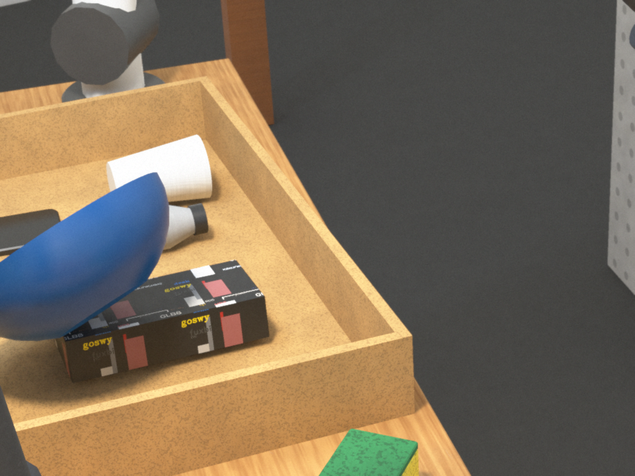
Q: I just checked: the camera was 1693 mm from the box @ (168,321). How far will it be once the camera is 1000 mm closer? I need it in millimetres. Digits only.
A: 693
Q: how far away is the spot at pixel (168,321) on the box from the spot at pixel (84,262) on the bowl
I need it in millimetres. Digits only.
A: 188
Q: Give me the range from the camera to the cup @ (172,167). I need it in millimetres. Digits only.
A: 2024
